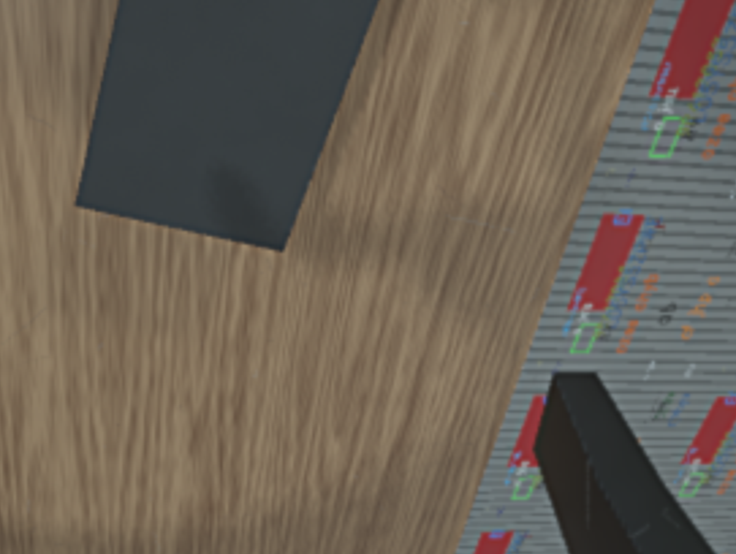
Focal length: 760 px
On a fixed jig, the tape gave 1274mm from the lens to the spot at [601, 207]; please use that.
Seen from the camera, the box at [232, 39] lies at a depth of 245mm.
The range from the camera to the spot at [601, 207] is 1274mm.
